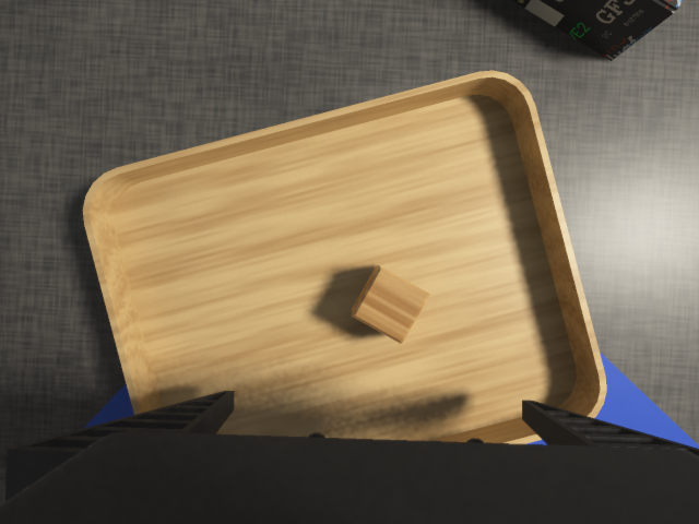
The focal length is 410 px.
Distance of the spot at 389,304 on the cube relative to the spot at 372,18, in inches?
4.8 inches
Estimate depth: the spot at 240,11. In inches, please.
6.8 inches
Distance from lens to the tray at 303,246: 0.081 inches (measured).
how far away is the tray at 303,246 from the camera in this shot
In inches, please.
It looks closer to 6.6 inches, so I'd double-check that 0.081 inches.
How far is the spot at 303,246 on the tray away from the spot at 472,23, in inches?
4.7 inches
